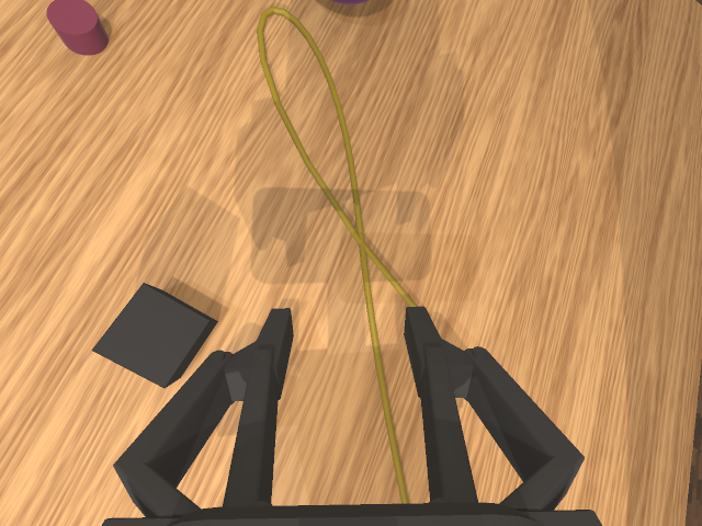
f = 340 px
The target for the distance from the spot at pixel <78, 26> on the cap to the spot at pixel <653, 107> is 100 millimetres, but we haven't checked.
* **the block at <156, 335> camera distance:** 132 millimetres
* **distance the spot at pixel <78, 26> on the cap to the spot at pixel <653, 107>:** 393 millimetres
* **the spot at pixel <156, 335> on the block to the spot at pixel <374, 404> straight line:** 109 millimetres
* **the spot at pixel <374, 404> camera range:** 178 millimetres
